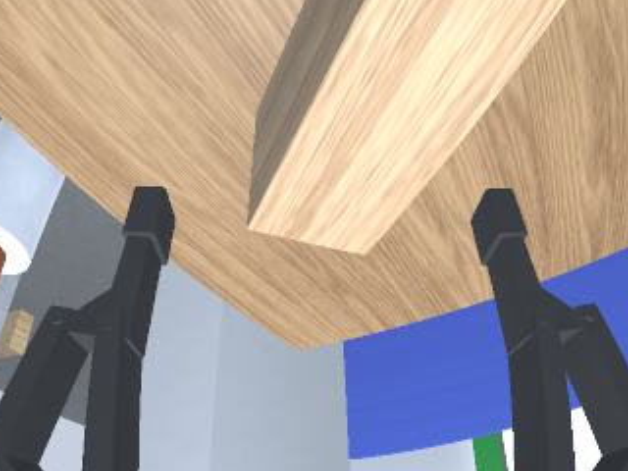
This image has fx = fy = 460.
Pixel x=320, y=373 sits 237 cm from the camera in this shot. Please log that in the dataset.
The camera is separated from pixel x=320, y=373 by 237 cm.
